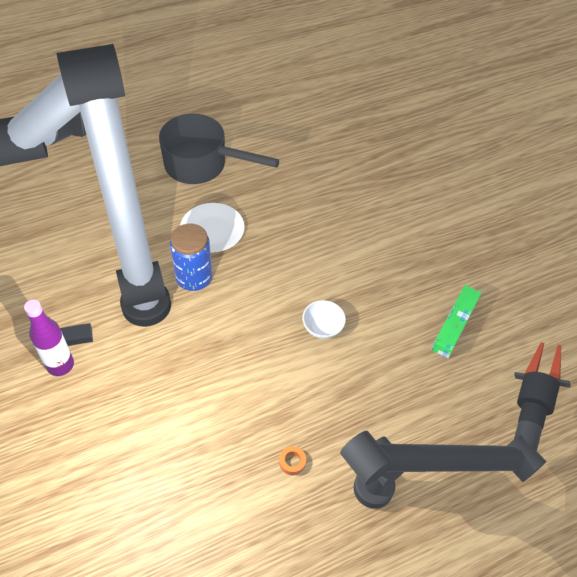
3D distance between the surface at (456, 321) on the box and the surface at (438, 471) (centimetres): 45.2
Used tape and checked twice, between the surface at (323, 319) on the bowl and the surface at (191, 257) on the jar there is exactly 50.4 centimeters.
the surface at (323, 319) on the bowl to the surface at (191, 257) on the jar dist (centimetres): 50.4
